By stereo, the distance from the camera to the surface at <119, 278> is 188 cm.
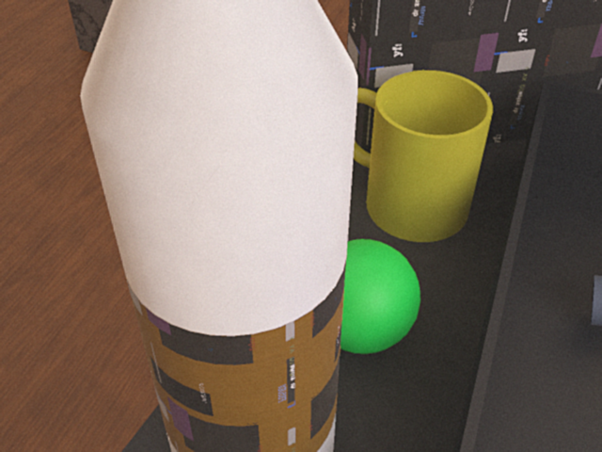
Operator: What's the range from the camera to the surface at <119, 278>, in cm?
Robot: 188 cm
